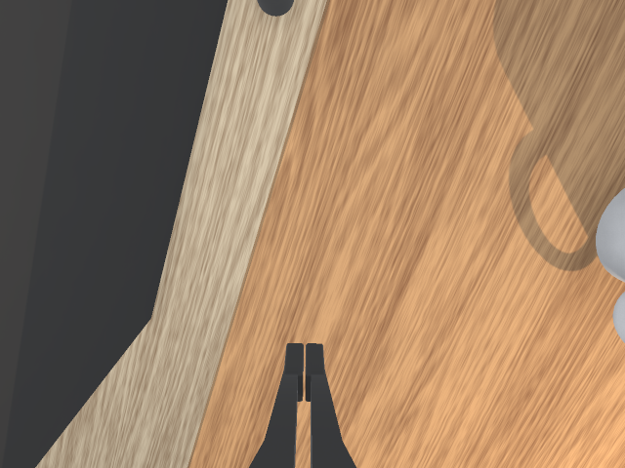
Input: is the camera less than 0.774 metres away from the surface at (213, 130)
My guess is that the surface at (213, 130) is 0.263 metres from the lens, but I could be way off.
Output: nope
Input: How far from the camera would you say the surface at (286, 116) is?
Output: about 1.024 metres
